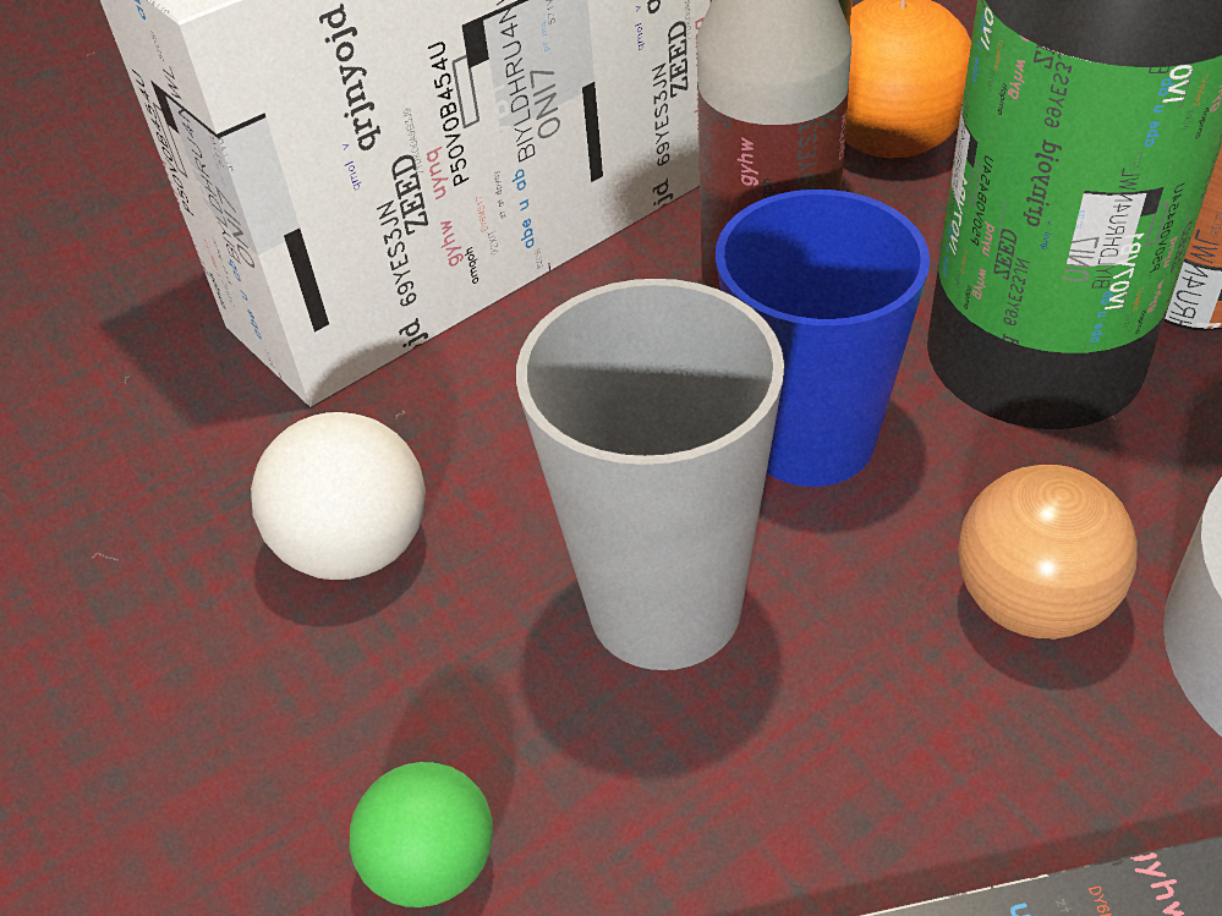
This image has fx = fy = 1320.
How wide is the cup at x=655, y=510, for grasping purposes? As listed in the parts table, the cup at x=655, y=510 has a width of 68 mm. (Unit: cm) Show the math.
Actual span = 6.8 cm (from the question)
So the width is 6.8 cm.
